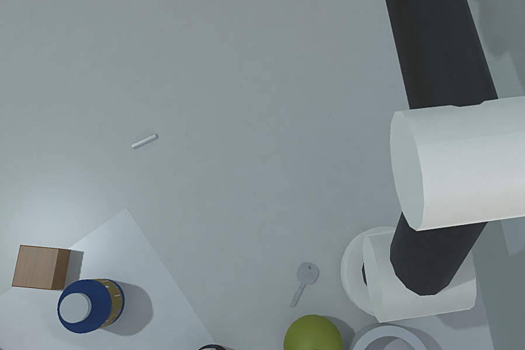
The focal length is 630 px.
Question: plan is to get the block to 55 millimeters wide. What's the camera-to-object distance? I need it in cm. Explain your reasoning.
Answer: Real size ≈ 5.9 cm
Endpoints: (16, 265), (66, 270)
Size in pixels = √((66 - 16)² + (270 - 265)²) = 50 px
Depth = focal length · real size / size in pixels = 630 · 5.9 / 50 = 74.3 cm
